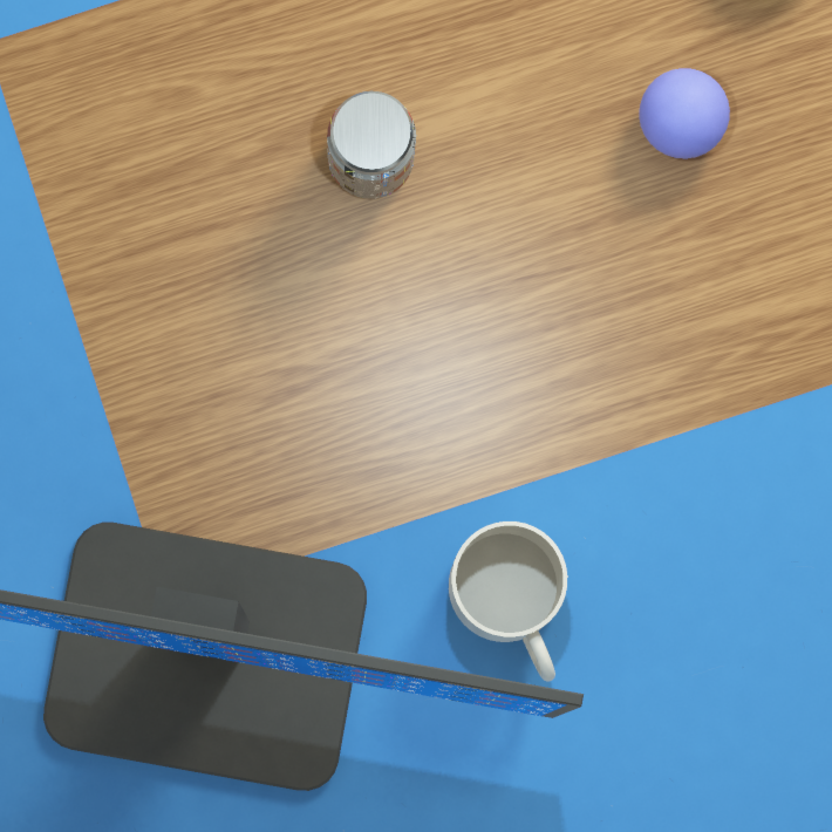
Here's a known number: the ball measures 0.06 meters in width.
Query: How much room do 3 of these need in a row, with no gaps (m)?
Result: 0.18
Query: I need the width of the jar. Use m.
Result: 0.06
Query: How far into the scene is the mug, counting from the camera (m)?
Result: 2.44
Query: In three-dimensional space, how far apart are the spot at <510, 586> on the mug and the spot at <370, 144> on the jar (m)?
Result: 0.32
